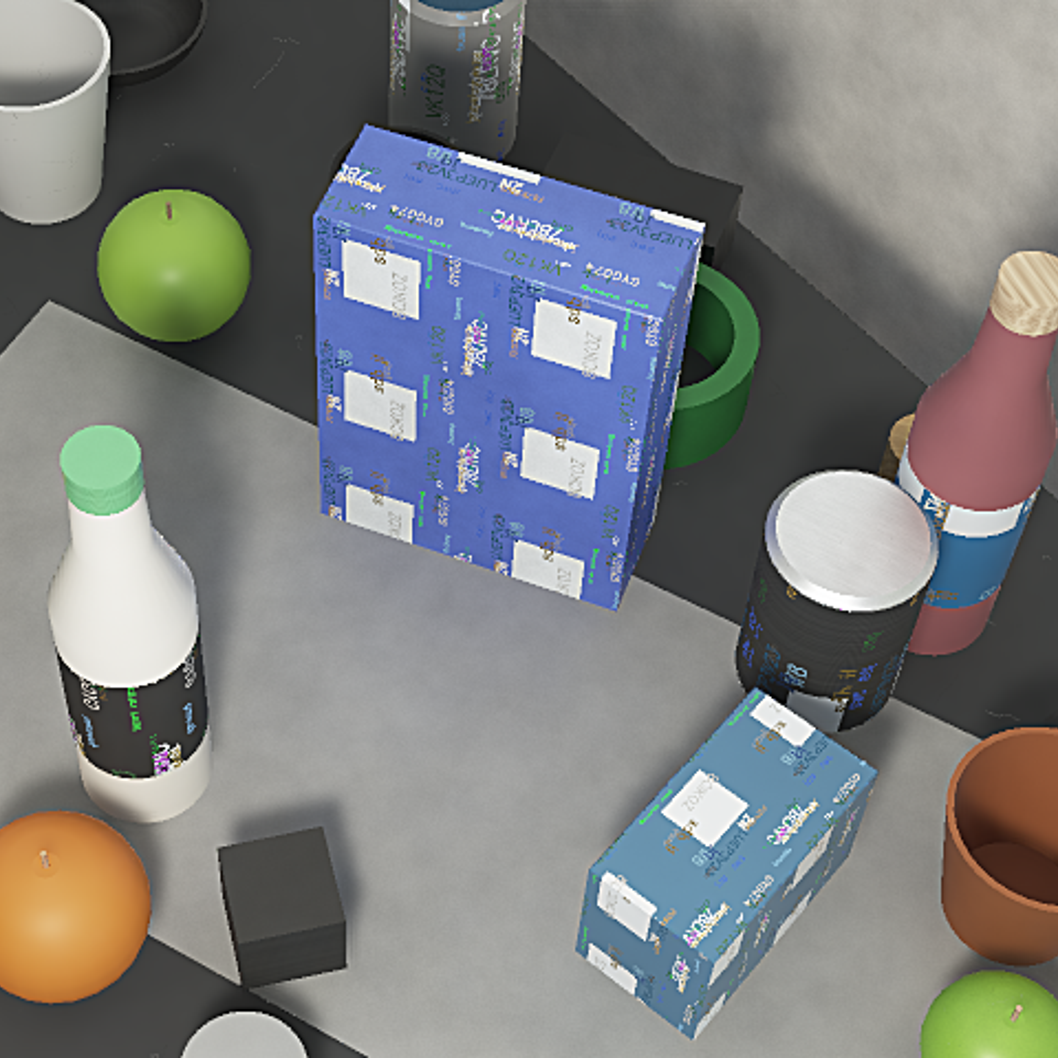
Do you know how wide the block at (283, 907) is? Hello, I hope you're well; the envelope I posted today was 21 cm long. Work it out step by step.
Distance ≈ 98.2 cm
Edges: (227, 919), (337, 896)
Size in the image = √((337 - 227)² + (919 - 896)²) = 112 px
Focal length ≈ 2370 px
True size = distance × size in the image / focal length = 98.2 × 112 / 2370 = 4.6 cm
